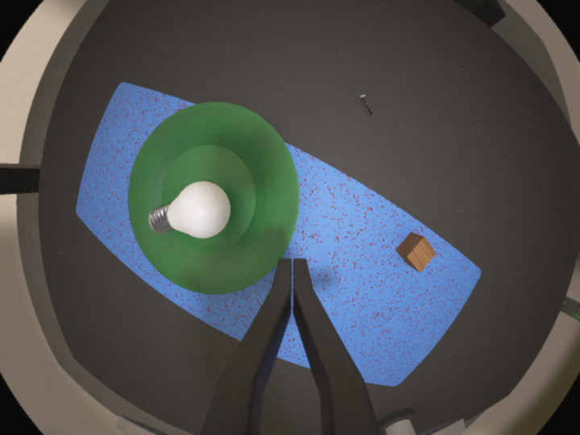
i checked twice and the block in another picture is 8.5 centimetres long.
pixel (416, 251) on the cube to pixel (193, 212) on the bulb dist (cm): 20.2
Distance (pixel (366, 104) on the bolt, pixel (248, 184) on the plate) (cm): 14.8
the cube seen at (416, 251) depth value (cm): 17.1
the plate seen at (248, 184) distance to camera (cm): 19.2
